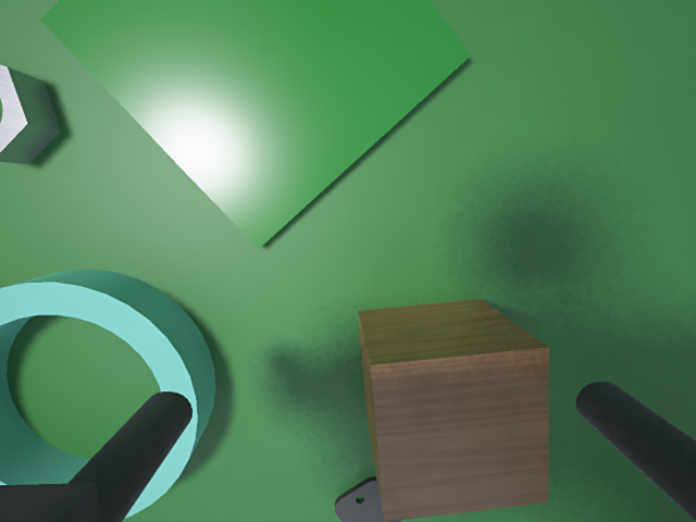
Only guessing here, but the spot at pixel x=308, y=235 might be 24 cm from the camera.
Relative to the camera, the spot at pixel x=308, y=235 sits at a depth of 16.1 cm.
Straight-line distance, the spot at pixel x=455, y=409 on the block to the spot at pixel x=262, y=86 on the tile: 13 cm.
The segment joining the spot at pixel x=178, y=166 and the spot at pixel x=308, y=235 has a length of 5.8 cm.
